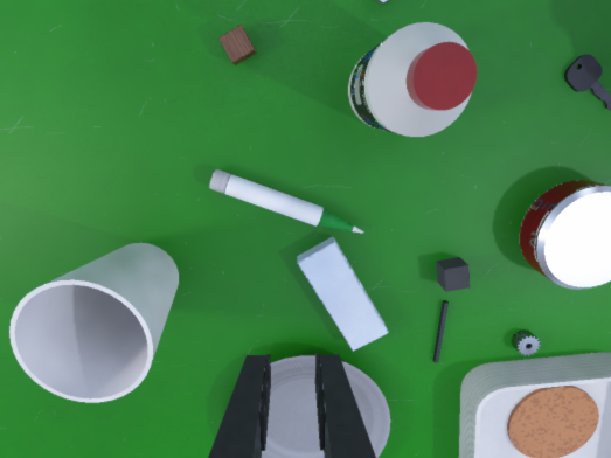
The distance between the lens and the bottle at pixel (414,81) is 20 centimeters.
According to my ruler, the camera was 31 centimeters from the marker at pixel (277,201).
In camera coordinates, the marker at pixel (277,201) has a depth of 31 centimeters.
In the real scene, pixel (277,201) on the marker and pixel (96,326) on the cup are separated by 16 centimeters, point to point.
